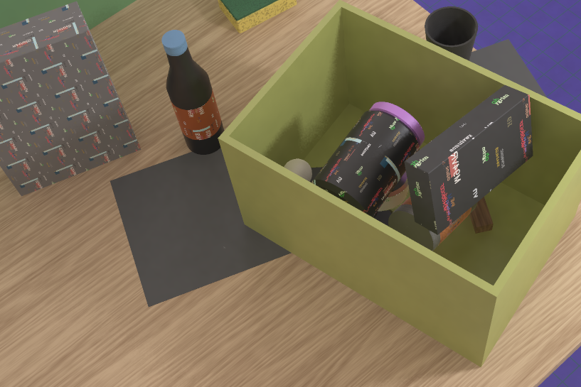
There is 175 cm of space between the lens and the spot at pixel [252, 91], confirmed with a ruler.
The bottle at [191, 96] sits 153.6 cm from the camera.
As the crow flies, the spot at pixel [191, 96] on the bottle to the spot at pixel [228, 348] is 42.3 cm.
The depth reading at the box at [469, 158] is 129.9 cm.
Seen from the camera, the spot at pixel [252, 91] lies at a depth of 175 cm.
